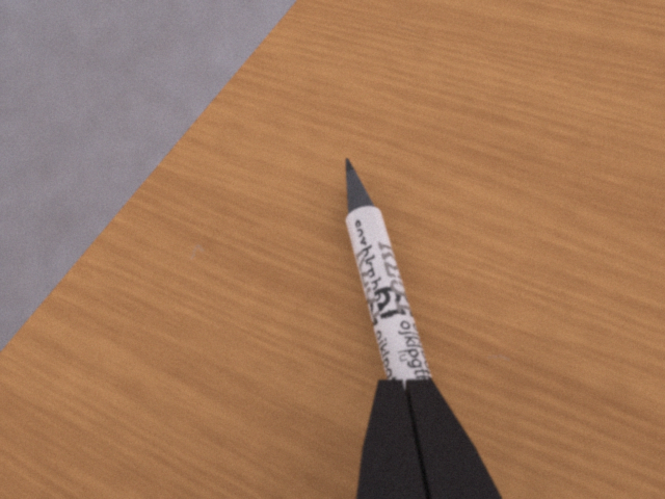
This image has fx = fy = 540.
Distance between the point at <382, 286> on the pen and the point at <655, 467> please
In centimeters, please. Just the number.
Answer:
6.2
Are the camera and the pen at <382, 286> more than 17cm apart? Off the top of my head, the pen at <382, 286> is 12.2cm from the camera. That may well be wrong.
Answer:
Nope.
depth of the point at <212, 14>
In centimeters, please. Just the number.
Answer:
68.1
